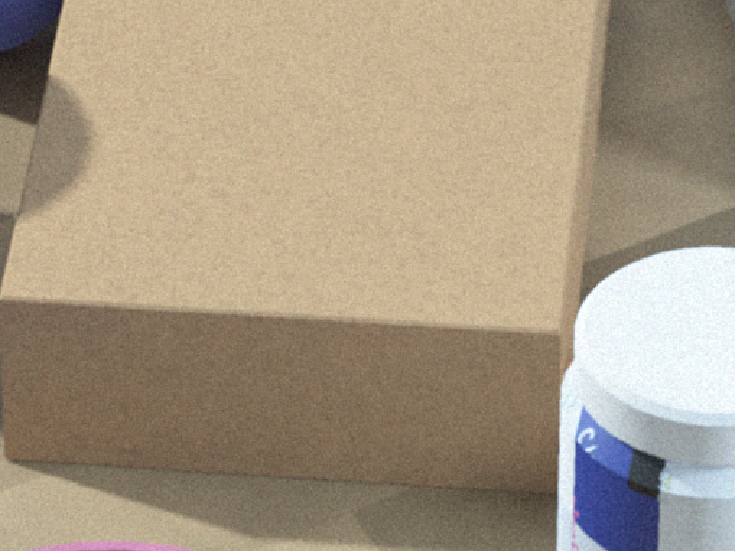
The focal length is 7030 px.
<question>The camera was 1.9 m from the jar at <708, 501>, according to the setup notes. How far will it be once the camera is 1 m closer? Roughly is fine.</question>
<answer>Going by the figure you gave, it's 0.9 m.</answer>
